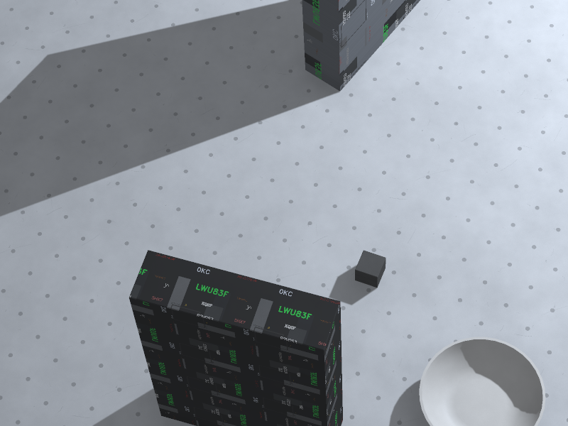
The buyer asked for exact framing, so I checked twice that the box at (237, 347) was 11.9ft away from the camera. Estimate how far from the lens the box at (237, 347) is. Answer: The answer is 11.9ft.
